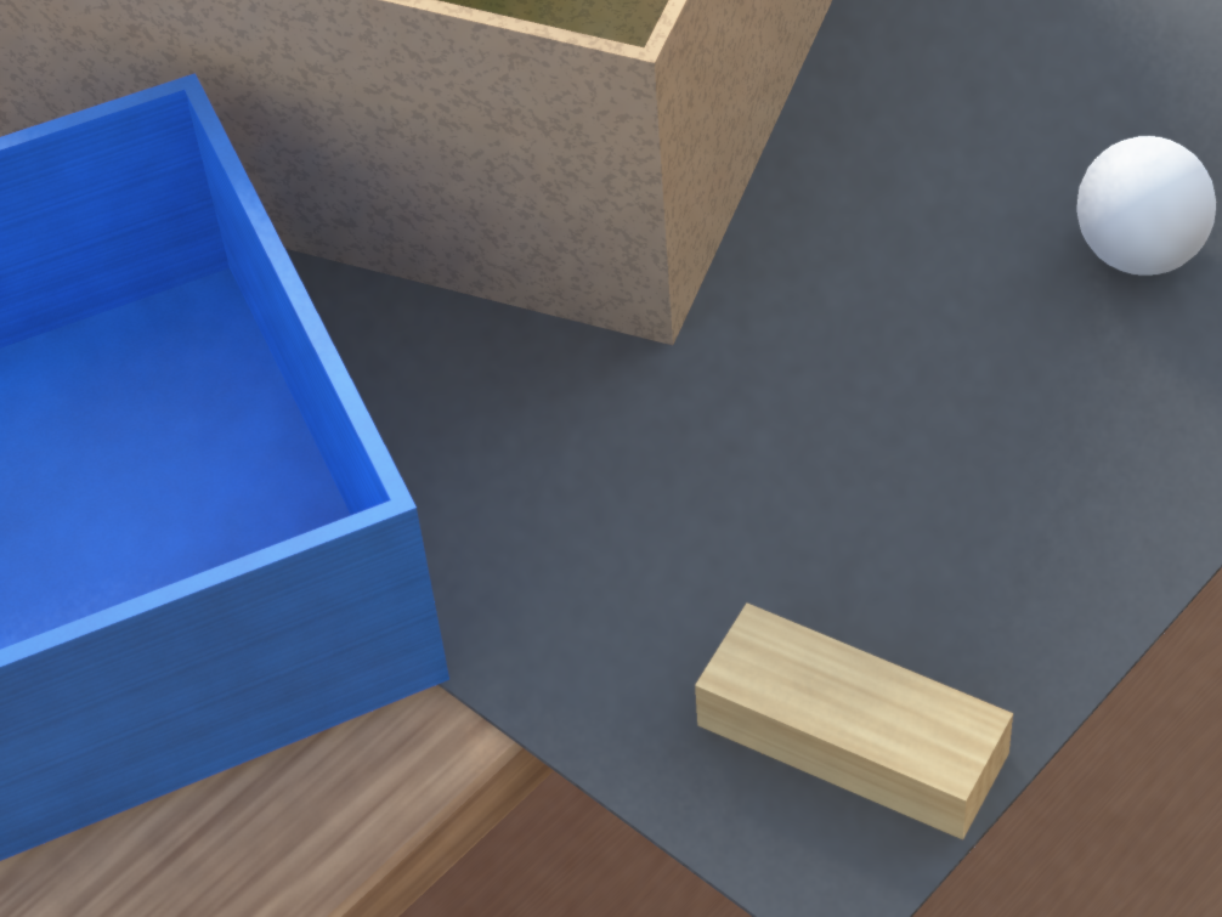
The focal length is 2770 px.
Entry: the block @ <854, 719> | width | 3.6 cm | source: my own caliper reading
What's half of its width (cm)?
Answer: 1.8 cm
